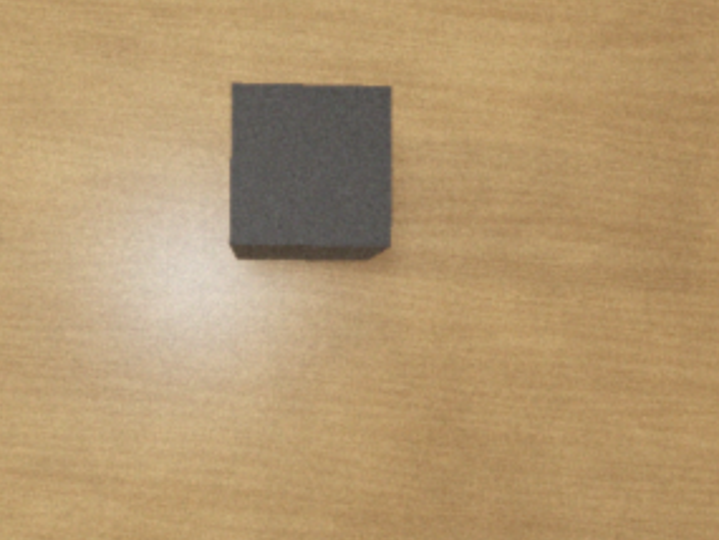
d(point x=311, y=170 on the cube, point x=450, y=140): 7.6 cm
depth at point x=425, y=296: 24.8 cm
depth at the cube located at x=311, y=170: 19.7 cm
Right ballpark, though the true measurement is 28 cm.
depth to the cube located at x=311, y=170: 28 cm
